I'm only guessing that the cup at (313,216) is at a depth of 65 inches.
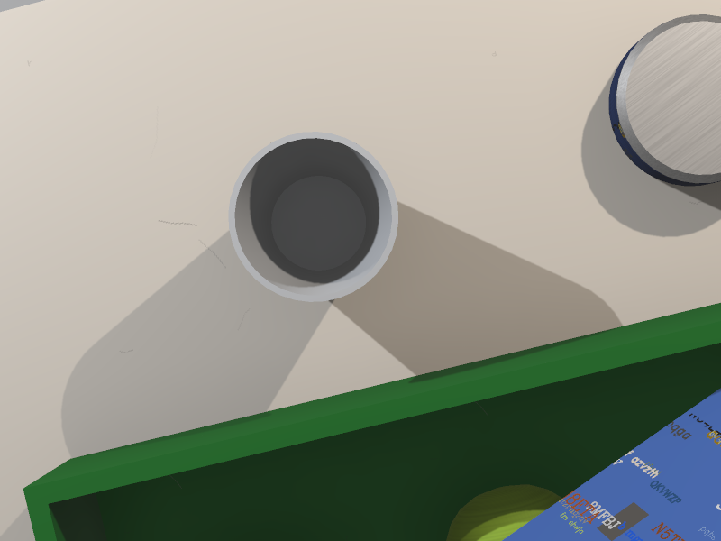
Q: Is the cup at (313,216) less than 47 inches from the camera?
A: yep
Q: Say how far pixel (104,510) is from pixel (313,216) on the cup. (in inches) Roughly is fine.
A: approx. 7 inches
